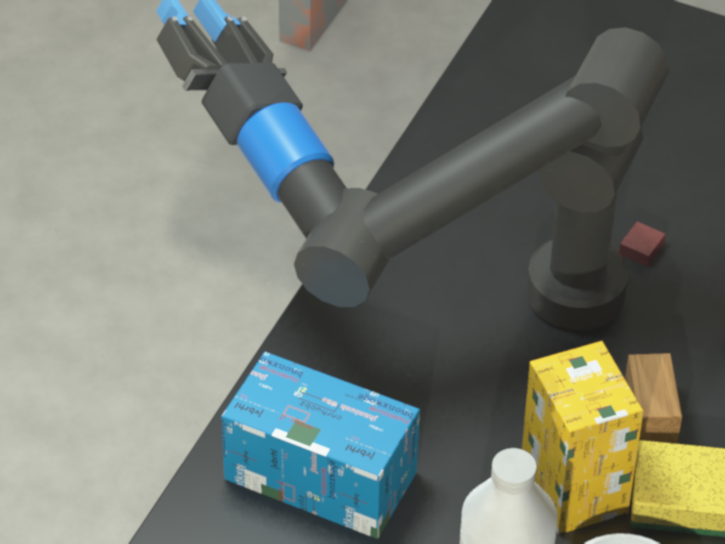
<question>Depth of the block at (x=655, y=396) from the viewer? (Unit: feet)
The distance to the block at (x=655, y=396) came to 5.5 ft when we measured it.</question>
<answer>5.5 ft</answer>
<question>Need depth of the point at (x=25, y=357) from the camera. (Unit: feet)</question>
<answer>about 8.3 ft</answer>
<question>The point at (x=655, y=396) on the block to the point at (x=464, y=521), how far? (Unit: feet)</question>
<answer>about 0.8 ft</answer>
